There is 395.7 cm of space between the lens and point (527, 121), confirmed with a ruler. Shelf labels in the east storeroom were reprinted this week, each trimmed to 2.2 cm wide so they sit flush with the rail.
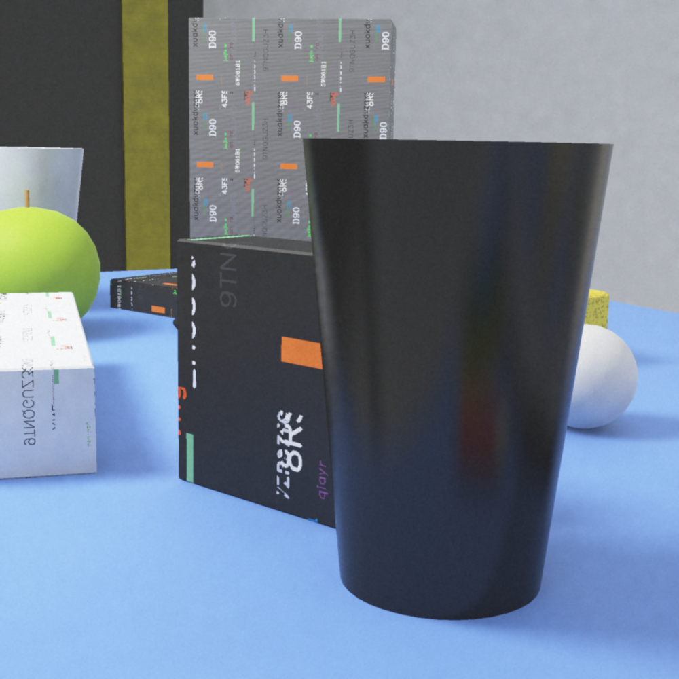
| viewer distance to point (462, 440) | 31.1 cm |
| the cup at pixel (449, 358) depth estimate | 30.4 cm |
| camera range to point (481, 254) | 29.6 cm |
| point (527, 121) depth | 395.7 cm |
